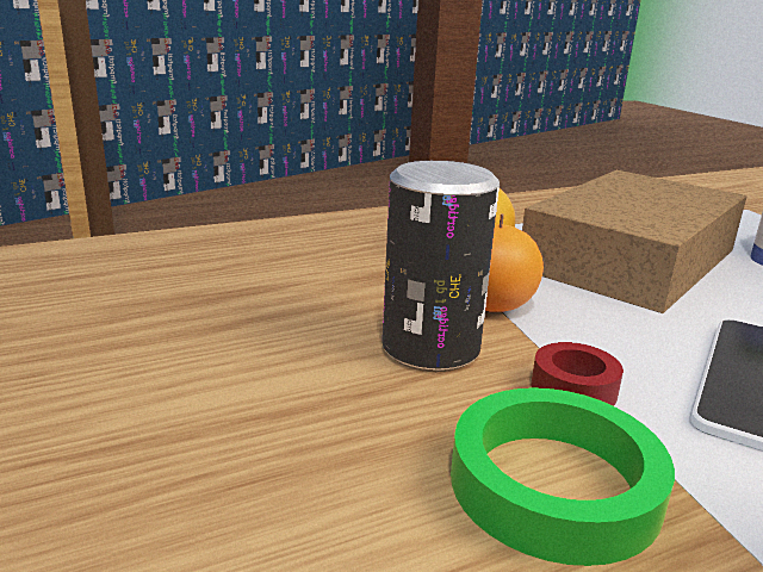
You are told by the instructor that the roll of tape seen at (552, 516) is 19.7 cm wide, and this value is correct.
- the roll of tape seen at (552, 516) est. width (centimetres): 19.7
